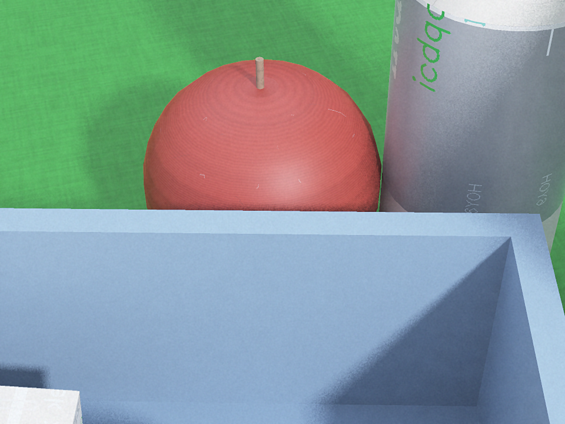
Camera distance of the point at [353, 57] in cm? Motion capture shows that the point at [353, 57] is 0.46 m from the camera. 46 cm
